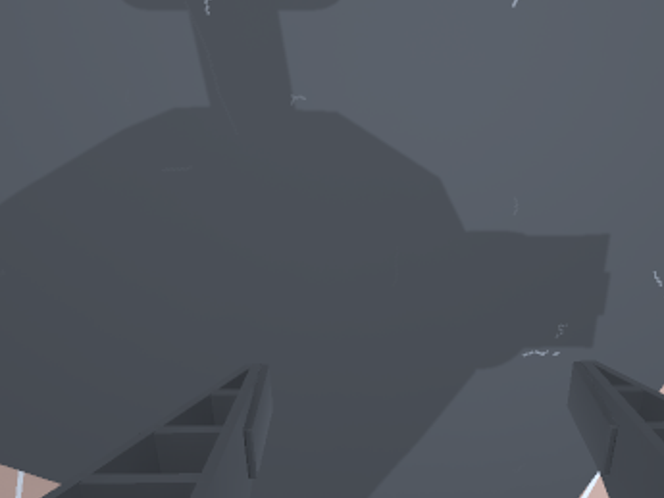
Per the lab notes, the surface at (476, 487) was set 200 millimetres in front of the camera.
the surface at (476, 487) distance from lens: 200 millimetres
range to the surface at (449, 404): 190 millimetres
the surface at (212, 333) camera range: 185 millimetres
